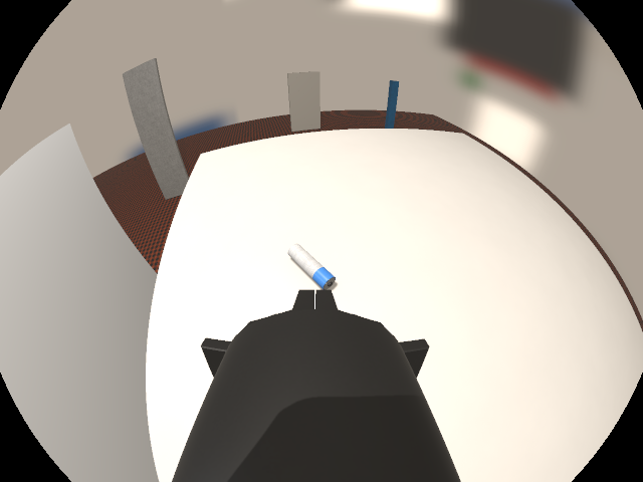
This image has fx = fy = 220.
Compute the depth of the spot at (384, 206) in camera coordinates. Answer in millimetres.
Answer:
260 millimeters.
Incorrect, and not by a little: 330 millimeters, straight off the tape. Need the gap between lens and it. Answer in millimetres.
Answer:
330 millimeters.
